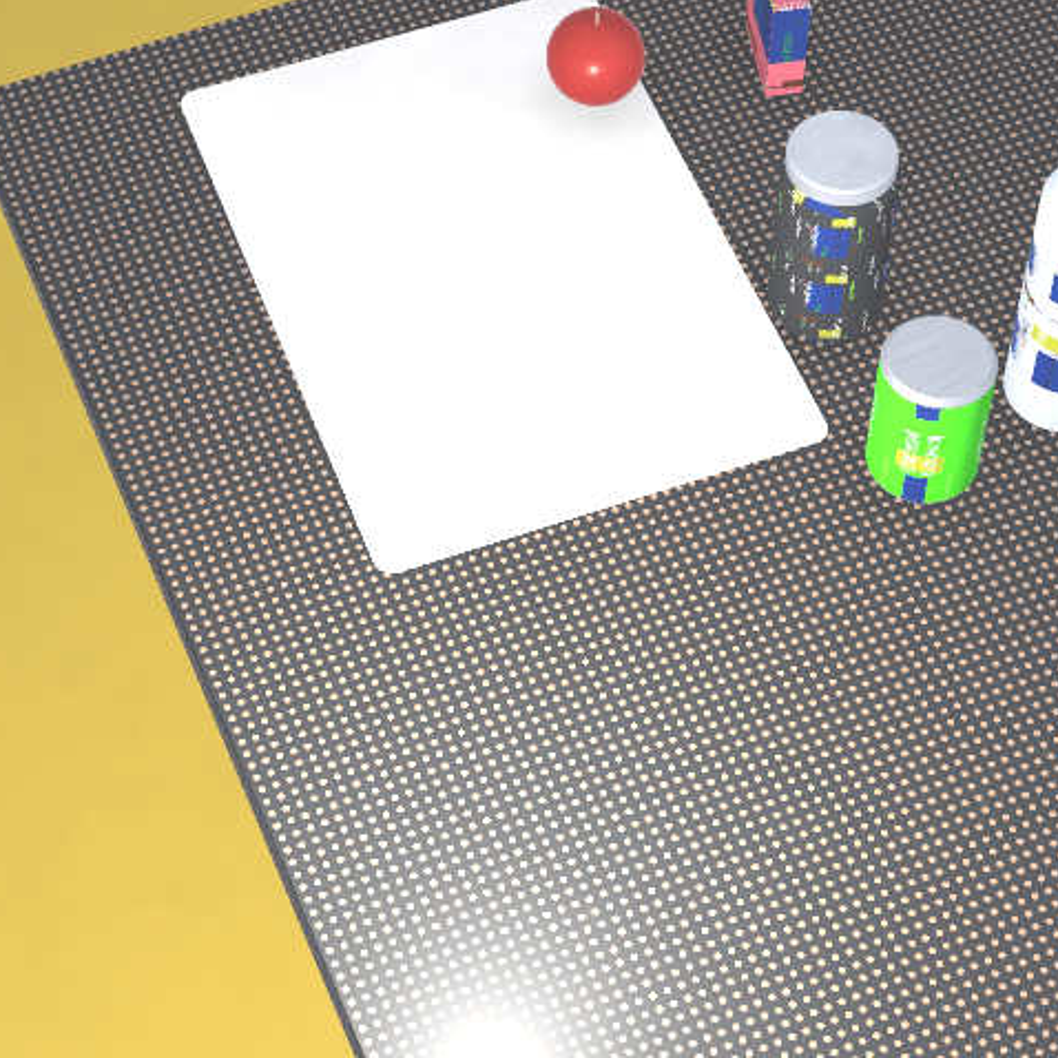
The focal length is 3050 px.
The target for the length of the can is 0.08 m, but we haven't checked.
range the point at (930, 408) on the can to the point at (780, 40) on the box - 0.37 m
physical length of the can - 0.12 m
